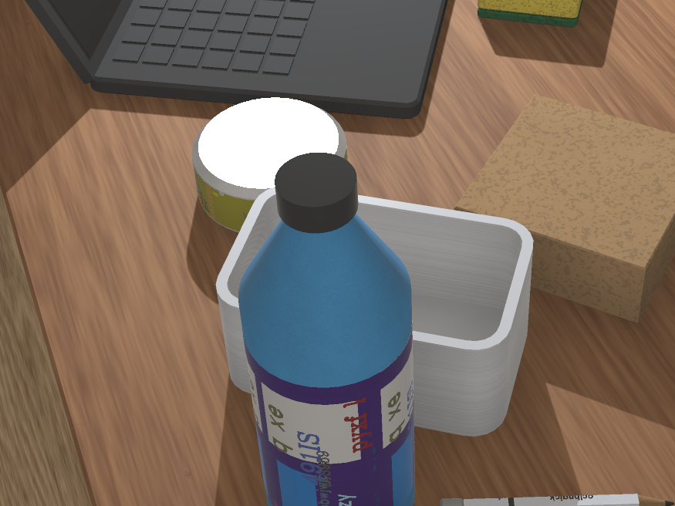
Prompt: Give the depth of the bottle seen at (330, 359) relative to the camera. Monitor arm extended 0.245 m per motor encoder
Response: 0.534 m

